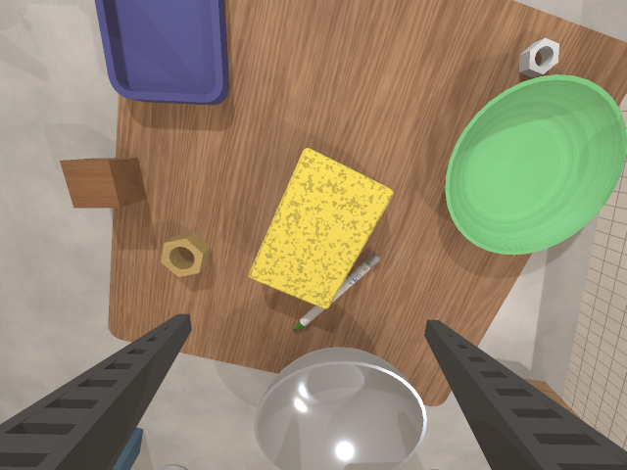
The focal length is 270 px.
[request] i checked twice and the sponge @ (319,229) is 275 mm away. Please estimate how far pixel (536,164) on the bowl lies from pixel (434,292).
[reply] The straight-line distance between pixel (536,164) on the bowl and pixel (434,292) is 183 mm.
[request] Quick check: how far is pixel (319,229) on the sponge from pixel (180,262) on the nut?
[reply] In the real scene, pixel (319,229) on the sponge and pixel (180,262) on the nut are separated by 179 mm, point to point.
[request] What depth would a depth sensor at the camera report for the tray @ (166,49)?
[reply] The tray @ (166,49) is at a depth of 262 mm.
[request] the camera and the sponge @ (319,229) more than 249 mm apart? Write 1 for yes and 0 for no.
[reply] 1
